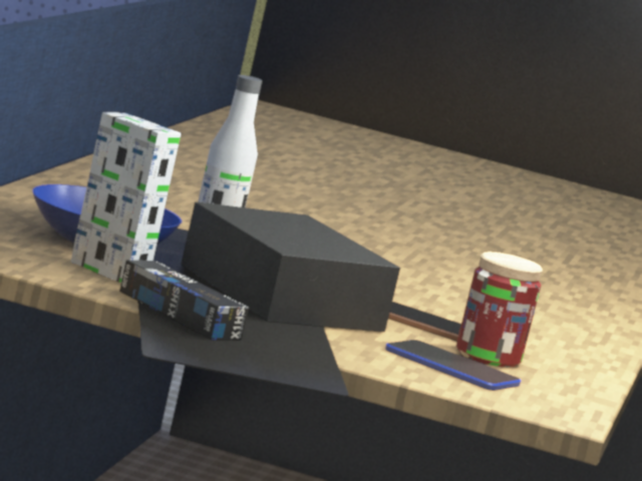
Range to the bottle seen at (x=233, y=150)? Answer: 10.2 feet
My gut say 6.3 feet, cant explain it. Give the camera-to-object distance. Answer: 10.2 feet
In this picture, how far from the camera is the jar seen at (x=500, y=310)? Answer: 9.6 feet
